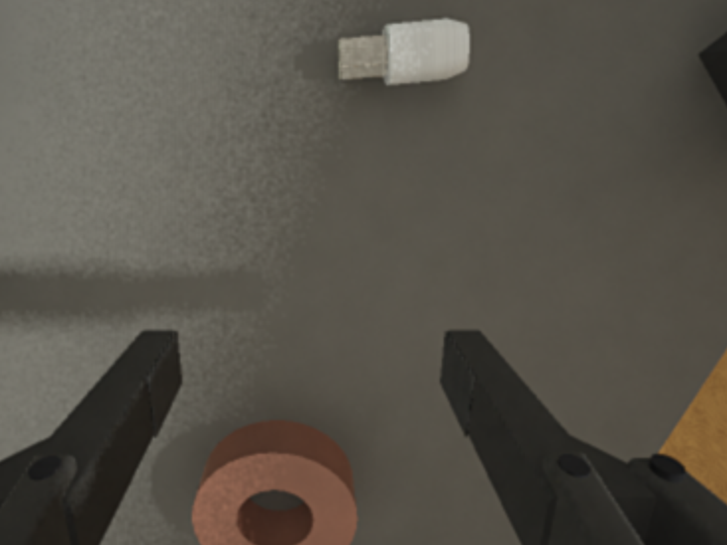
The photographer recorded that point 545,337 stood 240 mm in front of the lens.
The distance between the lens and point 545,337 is 240 mm.
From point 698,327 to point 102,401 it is 273 mm.
